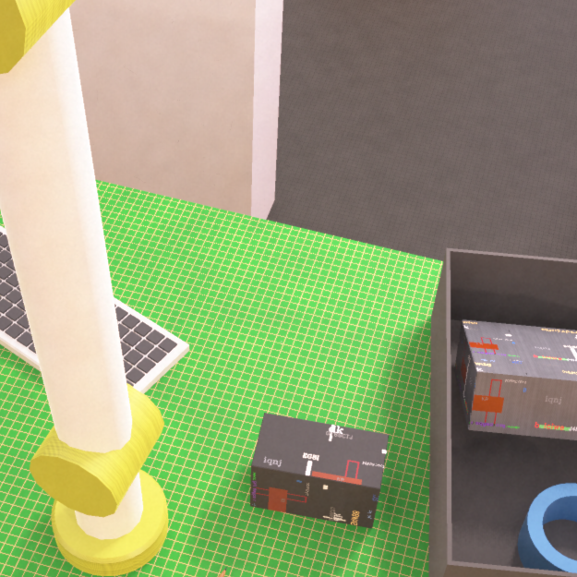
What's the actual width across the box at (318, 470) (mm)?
129
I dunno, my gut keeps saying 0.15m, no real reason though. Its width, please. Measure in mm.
129
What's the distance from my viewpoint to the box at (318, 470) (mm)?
1094
